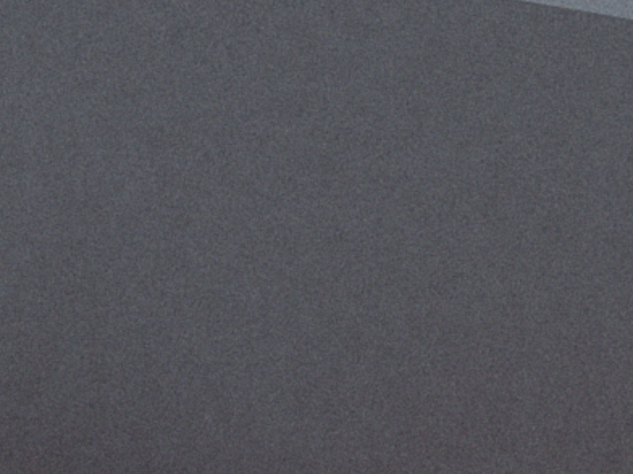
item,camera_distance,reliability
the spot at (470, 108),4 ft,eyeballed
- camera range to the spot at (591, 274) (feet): 4.9
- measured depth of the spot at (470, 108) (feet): 4.7
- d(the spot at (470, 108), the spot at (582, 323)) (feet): 0.3
